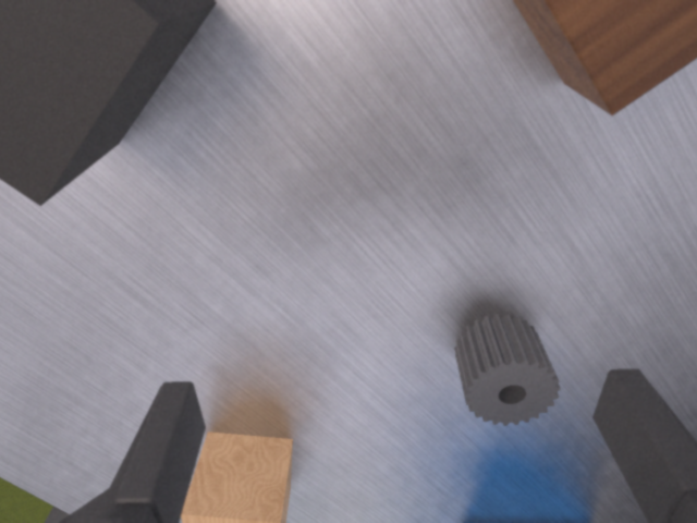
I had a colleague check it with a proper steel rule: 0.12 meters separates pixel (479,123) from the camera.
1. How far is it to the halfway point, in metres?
0.06 meters.
